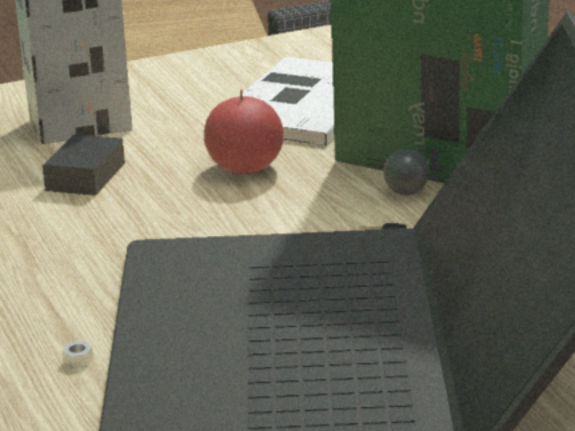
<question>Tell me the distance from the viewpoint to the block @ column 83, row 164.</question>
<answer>1452 mm</answer>
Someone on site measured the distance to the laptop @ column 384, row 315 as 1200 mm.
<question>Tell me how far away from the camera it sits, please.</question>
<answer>1200 mm</answer>
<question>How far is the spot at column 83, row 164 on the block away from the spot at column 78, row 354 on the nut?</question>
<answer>297 mm</answer>
